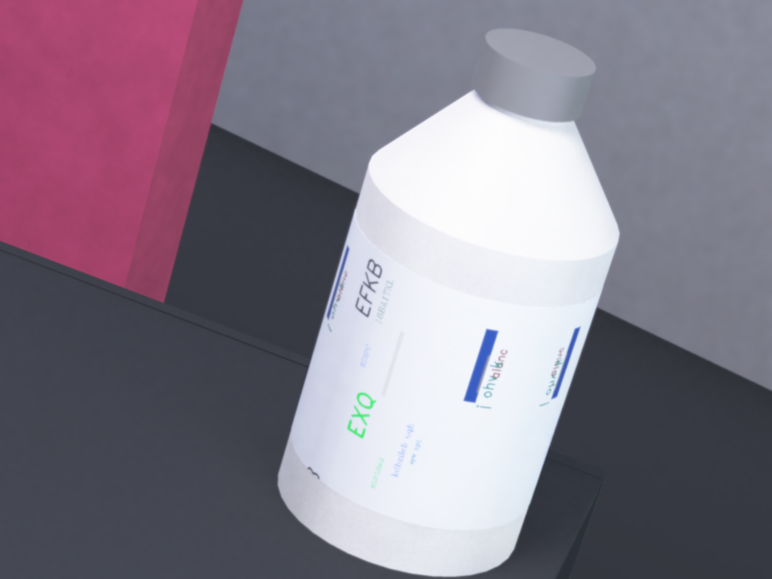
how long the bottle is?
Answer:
Looks like 14.8 cm.
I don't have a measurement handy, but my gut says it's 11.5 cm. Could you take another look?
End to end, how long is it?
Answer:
About 14.8 cm, I think.
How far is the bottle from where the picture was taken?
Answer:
Depth: 68.4 cm.
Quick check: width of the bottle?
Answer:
Probably around 6.8 cm.
